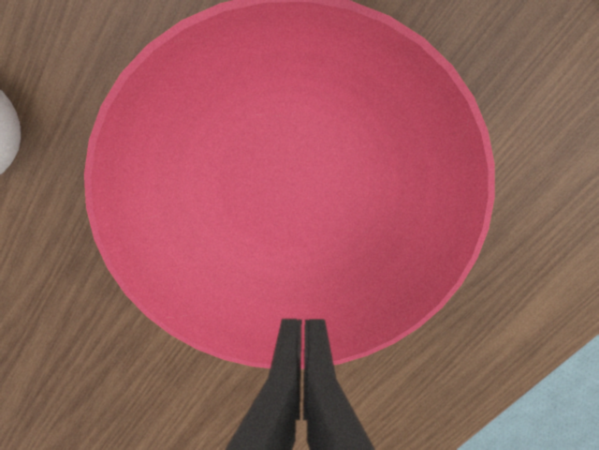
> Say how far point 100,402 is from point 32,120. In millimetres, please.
Approx. 204 millimetres.
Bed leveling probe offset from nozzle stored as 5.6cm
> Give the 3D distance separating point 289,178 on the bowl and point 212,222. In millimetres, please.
Approx. 51 millimetres.
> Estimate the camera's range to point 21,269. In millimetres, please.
Approx. 276 millimetres.
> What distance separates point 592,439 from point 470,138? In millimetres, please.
Approx. 1940 millimetres.
